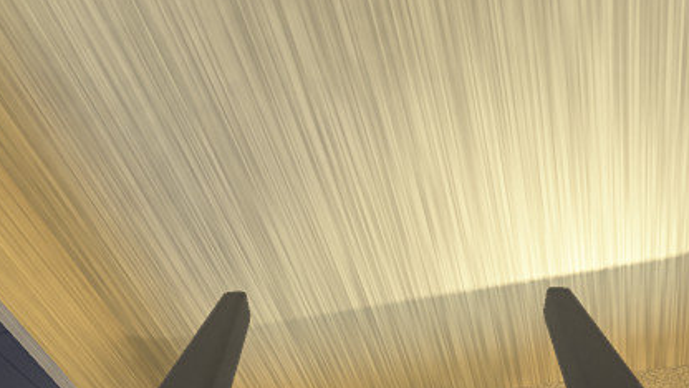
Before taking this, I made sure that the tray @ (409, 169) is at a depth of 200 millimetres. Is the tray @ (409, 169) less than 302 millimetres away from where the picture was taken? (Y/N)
Y.
